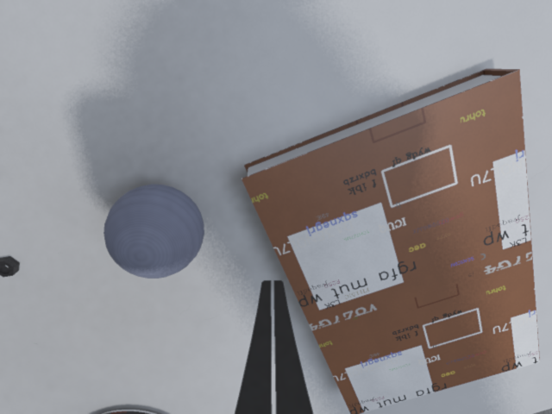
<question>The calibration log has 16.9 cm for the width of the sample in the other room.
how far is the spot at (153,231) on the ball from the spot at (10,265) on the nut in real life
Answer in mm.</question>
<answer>105 mm</answer>
